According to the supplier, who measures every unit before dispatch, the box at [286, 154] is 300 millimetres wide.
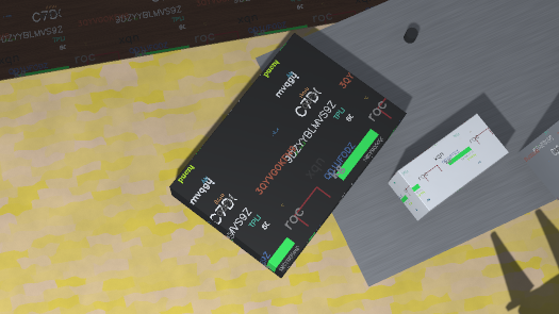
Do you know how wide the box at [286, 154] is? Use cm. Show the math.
Physical size ≈ 30.0 cm (your figure)
Answer: 30.0 cm
